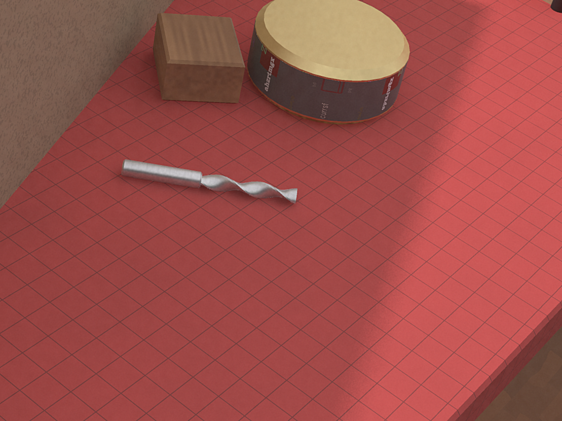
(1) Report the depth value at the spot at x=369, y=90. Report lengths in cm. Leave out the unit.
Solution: 60
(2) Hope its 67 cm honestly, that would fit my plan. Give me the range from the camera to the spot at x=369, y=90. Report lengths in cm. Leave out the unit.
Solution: 60
